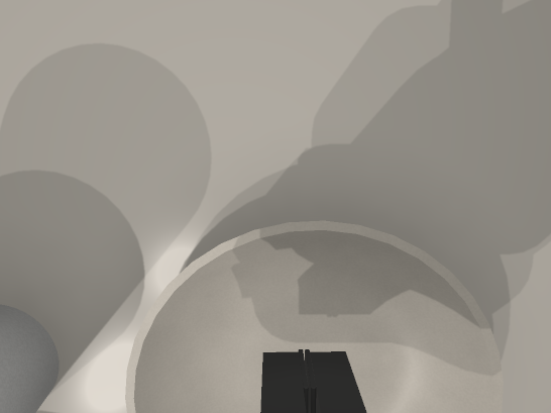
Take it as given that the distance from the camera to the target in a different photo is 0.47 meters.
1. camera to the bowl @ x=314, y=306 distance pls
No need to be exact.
0.15 meters.
